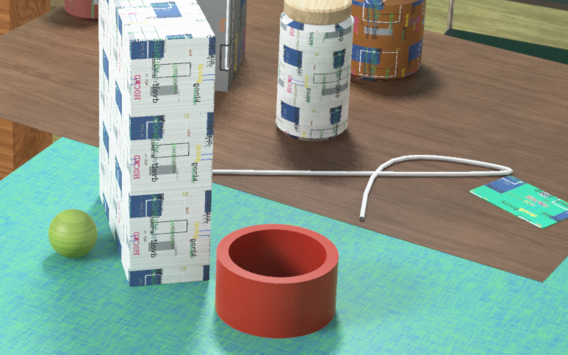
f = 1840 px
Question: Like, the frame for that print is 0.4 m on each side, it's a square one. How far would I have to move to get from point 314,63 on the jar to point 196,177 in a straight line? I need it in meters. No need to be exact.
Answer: 0.3 m

